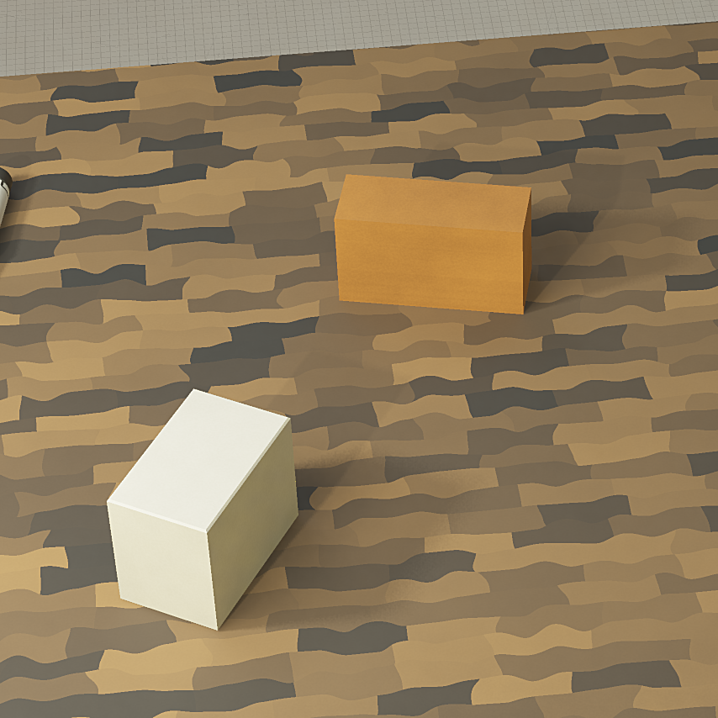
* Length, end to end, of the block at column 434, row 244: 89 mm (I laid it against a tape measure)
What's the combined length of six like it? 534 mm.
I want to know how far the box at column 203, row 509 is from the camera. 1172 mm.
